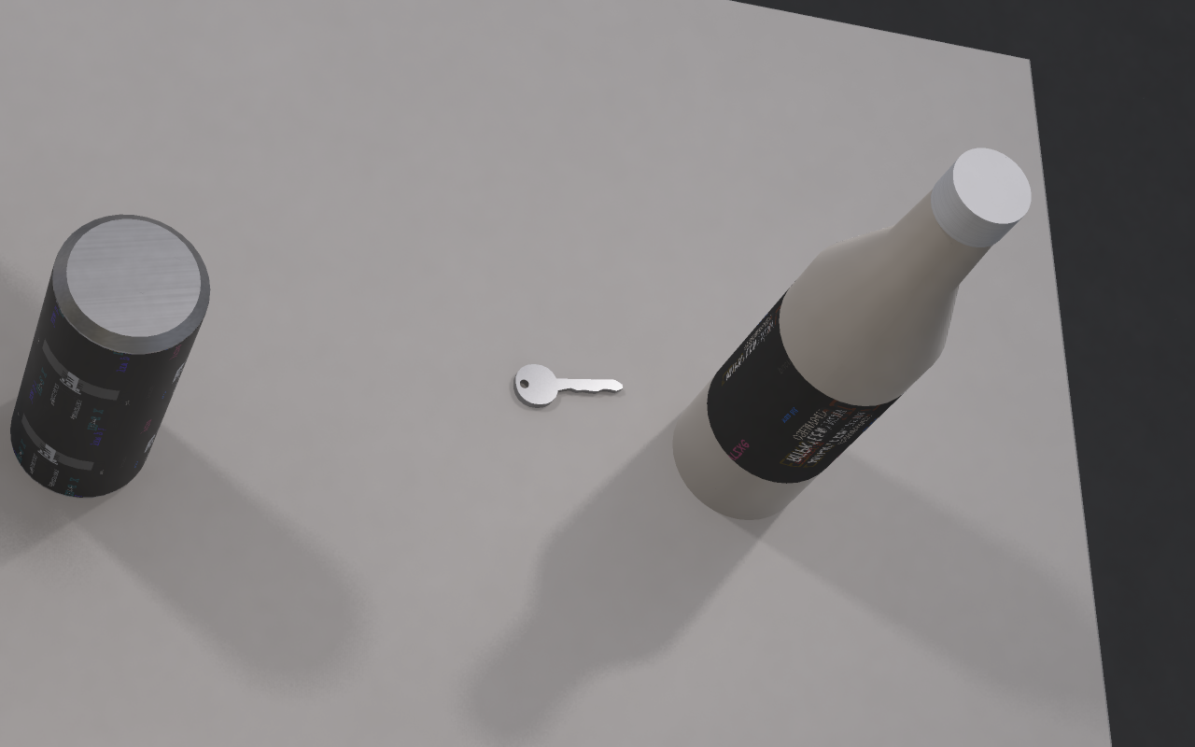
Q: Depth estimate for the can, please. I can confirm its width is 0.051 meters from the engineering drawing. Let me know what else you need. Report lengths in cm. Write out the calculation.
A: Physical span = 5.1 cm (given)
Opposite edges: (36, 333), (177, 380)
Span in the image = √((177 − 36)² + (380 − 333)²) = 149 px
Focal length ≈ 2310 px
Depth = focal length × physical span ÷ span in the image = 2310 × 5.1 ÷ 149 = 79.1 cm
